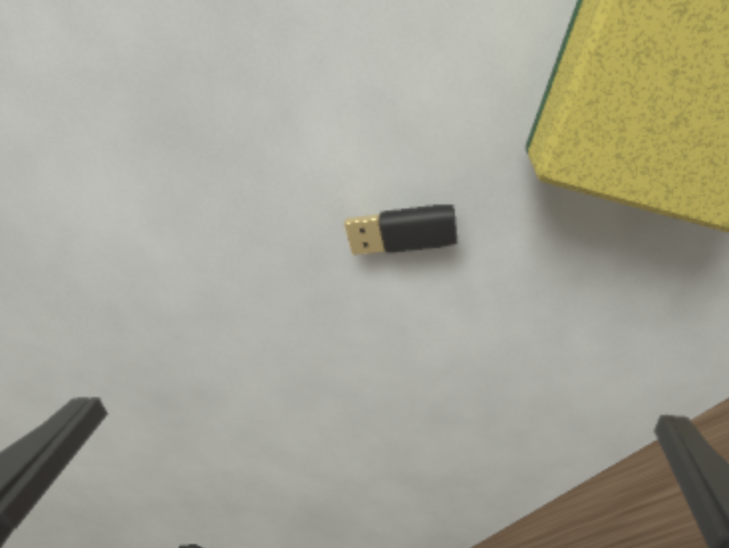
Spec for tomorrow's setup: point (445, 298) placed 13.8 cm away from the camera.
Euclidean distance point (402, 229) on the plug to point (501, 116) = 4.6 cm
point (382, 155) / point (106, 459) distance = 22.1 cm
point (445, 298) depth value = 18.1 cm
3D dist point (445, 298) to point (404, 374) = 4.3 cm
